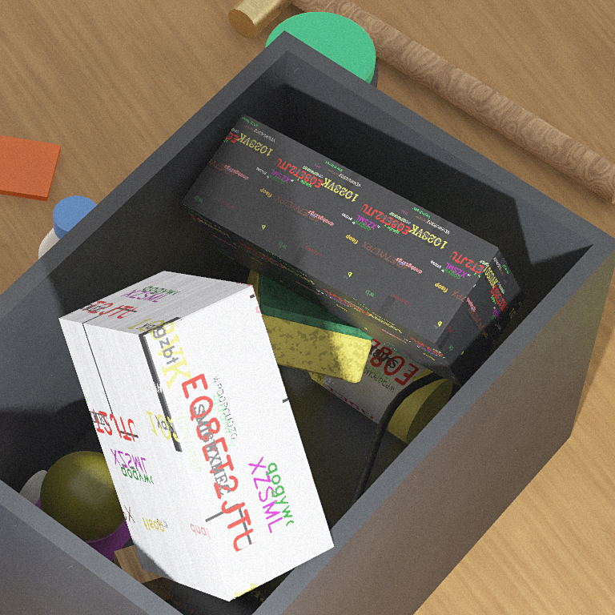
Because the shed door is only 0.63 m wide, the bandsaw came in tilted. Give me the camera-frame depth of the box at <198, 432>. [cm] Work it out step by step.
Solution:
Real span: about 19.0 cm
Edge pixels: (147, 278), (251, 589)
Apparent span = sqrt((251 - 147)^2 + (589 - 278)^2) = 328 px
Focal length: about 2690 px
Depth = focal length * real span / apparent span = 2690 * 19.0 / 328 = 155.8 cm
